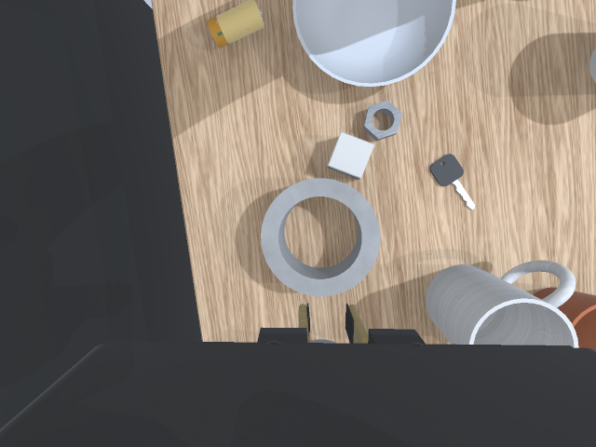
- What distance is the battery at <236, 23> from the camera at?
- The camera is 13.3 in from the battery at <236, 23>.
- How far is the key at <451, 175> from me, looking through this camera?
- Approximately 14 in.
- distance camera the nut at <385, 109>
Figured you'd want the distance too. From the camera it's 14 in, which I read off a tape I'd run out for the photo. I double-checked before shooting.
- The camera is 14 in from the nut at <385, 109>.
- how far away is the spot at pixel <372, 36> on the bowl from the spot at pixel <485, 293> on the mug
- I get 10.4 in.
